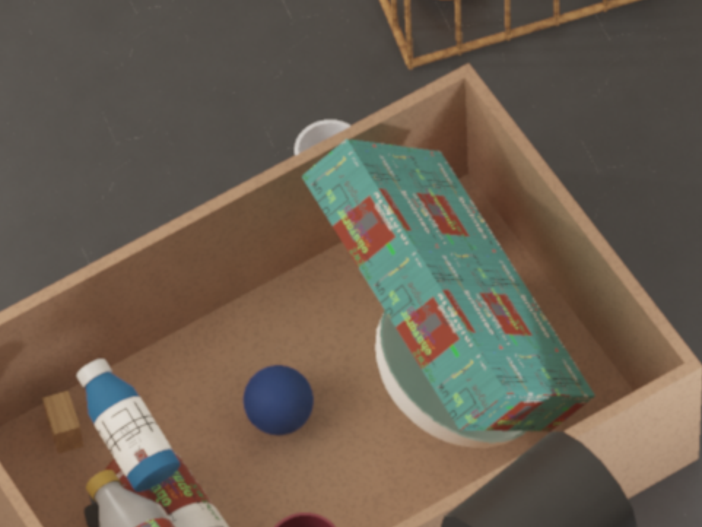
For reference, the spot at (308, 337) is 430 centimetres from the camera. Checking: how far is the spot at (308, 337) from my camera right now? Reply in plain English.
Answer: Seen from the camera, the spot at (308, 337) lies at a depth of 430 centimetres.
